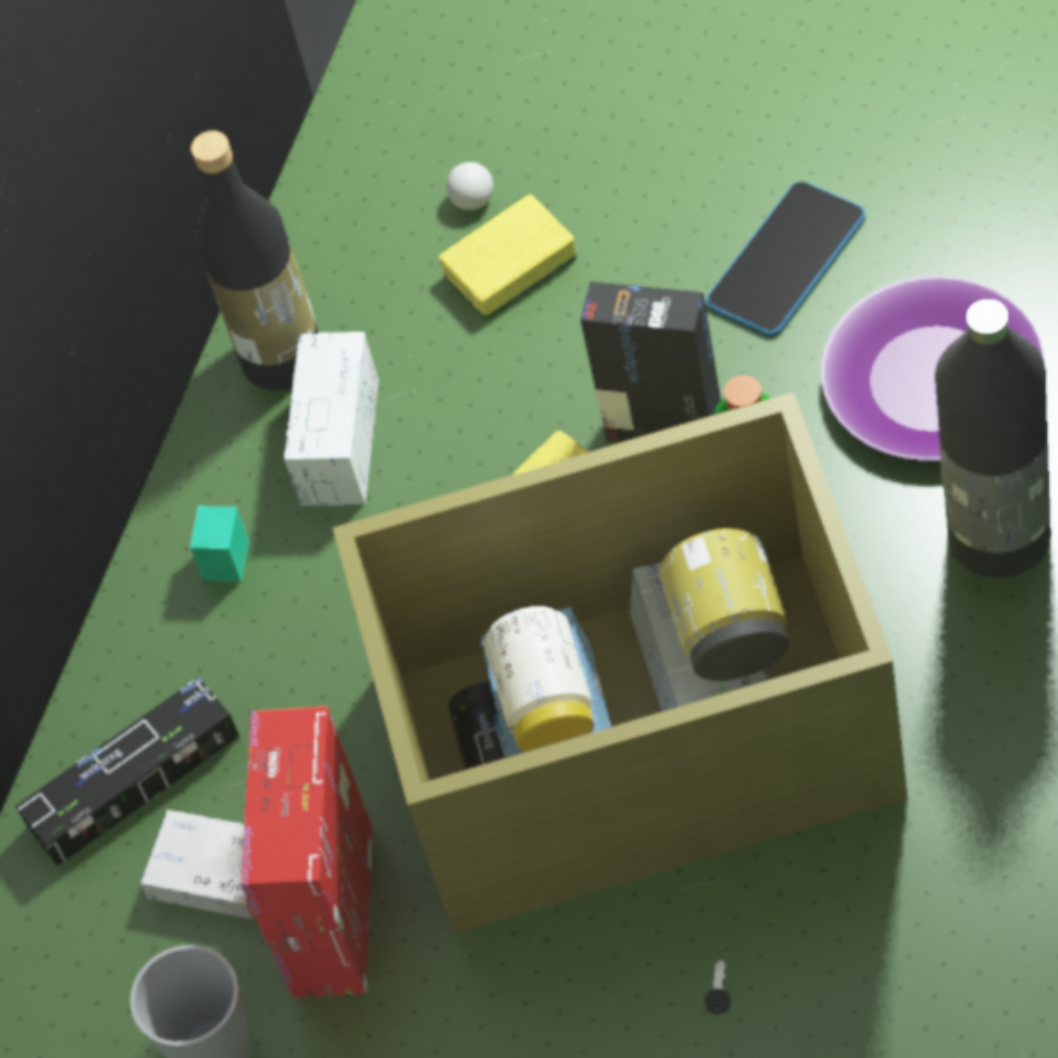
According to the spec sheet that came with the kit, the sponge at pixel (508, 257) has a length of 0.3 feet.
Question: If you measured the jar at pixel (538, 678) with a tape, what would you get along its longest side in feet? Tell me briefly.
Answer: 0.3 feet.

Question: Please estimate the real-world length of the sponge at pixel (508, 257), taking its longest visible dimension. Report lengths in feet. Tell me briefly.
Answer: 0.3 feet.

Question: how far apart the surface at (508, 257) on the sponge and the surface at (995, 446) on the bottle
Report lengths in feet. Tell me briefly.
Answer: 1.5 feet

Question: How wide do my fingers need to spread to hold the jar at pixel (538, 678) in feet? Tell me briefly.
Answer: 0.2 feet wide.

